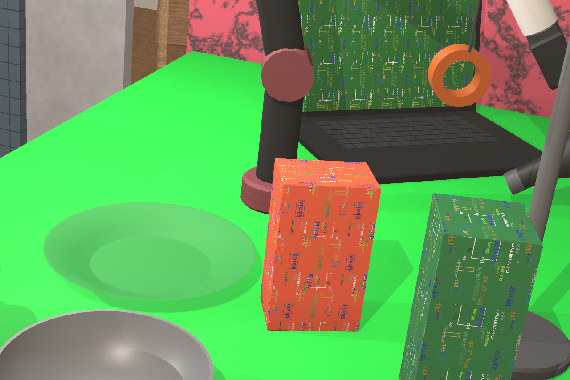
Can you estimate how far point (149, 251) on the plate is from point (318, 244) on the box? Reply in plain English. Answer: Measured point to point, point (318, 244) on the box and point (149, 251) on the plate are 22.7 cm apart.
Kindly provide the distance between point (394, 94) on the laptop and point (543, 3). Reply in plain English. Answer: The straight-line distance between point (394, 94) on the laptop and point (543, 3) is 44.8 cm.
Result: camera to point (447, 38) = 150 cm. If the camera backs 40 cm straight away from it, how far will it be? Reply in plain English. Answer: That comes to 190 cm.
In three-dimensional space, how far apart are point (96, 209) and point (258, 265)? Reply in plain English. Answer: The straight-line distance between point (96, 209) and point (258, 265) is 19.3 cm.
